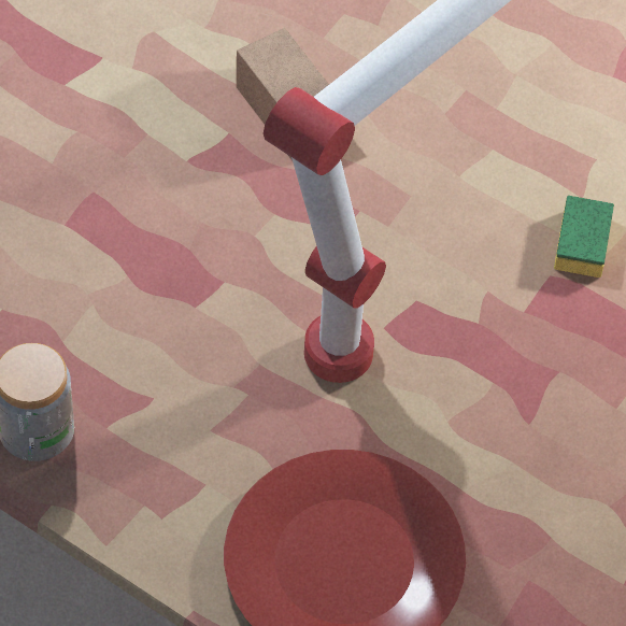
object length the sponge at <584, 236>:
0.09 m
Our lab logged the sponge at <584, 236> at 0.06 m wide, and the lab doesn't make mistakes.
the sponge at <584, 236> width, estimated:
0.06 m
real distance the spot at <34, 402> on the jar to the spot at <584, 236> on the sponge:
0.75 m
